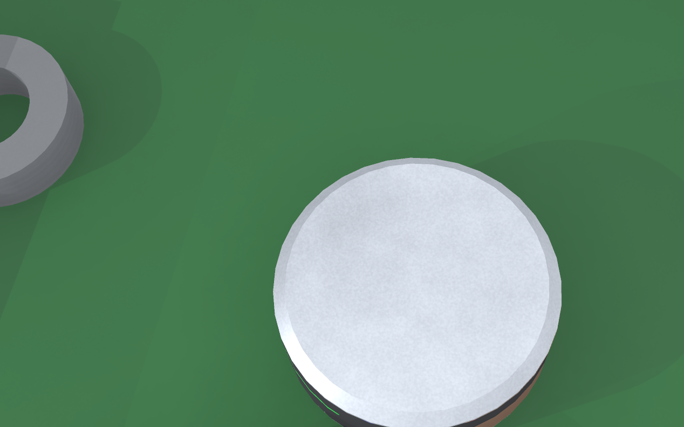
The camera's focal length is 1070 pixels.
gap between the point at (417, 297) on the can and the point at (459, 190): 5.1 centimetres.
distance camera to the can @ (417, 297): 42.9 centimetres
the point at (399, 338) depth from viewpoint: 42.3 centimetres
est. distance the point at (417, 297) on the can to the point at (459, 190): 5.1 centimetres
